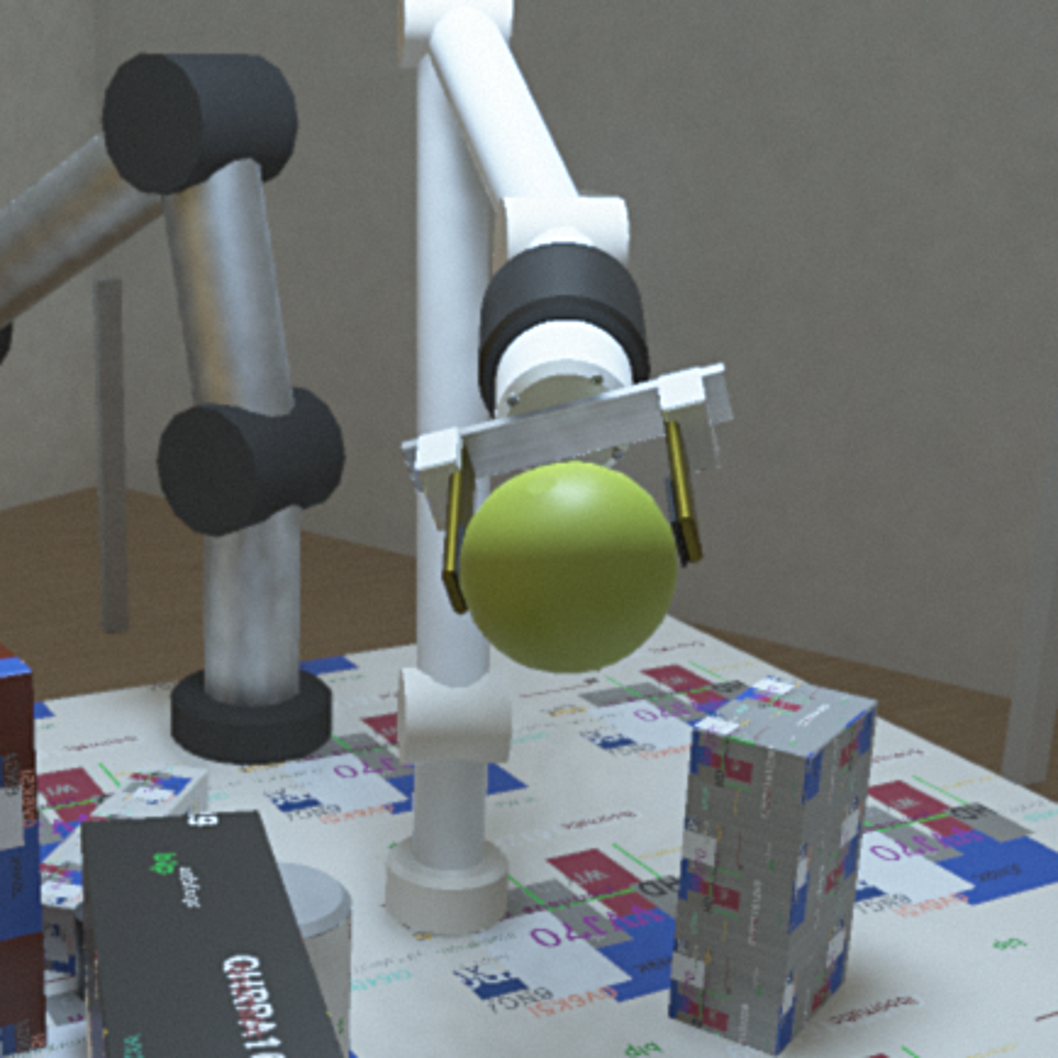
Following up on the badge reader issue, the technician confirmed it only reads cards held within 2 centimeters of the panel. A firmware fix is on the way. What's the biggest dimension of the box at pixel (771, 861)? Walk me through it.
Depth ≈ 85.1 cm
Opposite edges: (745, 1045), (789, 680)
Size in pixels = √((789 - 745)² + (1045 - 680)²) = 368 px
Focal length ≈ 1720 px
Physical size = depth · size in pixels / focal length = 85.1 · 368 / 1720 = 18.2 cm
